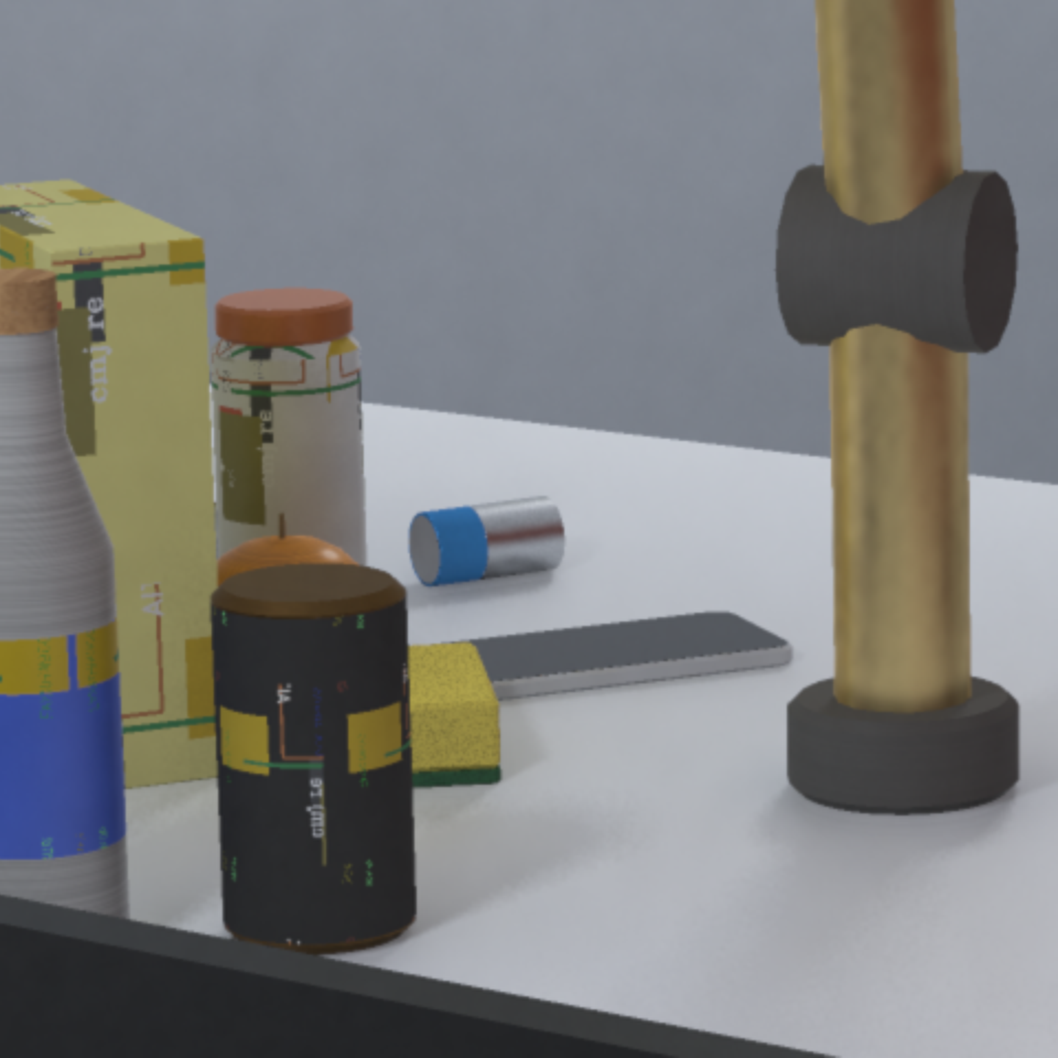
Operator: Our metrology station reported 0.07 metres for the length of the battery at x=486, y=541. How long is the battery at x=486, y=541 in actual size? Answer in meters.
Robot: 0.07 metres
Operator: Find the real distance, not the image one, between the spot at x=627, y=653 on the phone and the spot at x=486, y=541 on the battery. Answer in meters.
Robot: 0.18 metres
